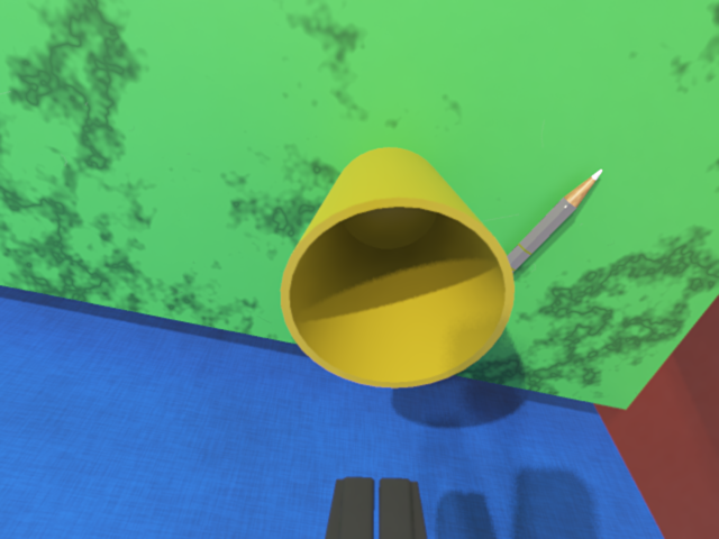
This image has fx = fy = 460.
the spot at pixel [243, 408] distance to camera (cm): 27.8
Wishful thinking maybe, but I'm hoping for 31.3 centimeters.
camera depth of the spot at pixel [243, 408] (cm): 27.8
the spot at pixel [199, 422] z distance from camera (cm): 26.3
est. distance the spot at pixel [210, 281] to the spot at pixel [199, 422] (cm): 8.1
